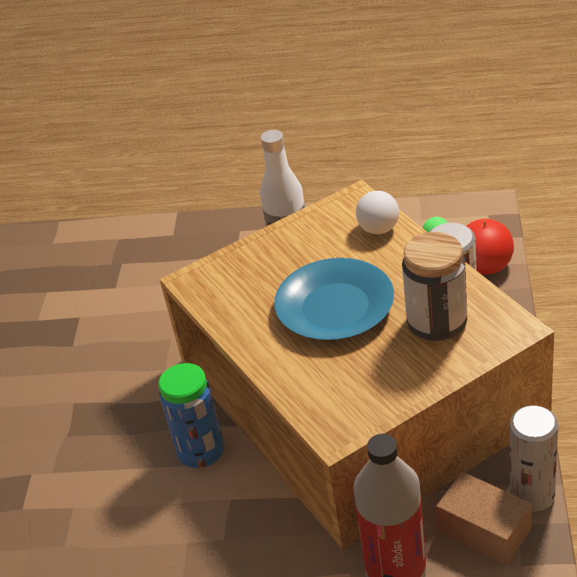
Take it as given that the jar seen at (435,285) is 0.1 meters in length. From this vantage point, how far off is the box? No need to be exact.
1.01 meters
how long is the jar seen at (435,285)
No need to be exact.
0.1 meters
